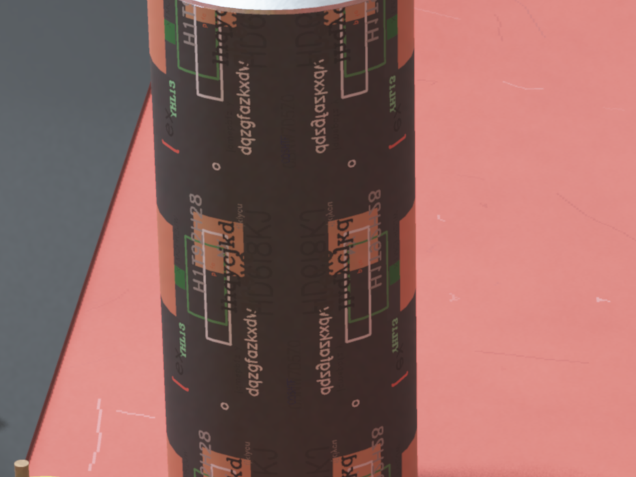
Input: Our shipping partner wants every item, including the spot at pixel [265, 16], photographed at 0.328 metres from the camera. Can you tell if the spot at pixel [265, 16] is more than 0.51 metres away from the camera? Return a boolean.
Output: true
